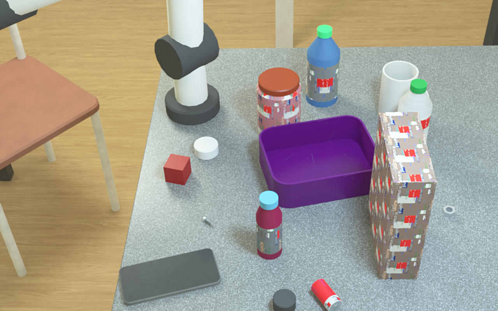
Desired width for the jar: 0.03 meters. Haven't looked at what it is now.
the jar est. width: 0.08 meters
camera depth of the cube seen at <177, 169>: 1.31 meters
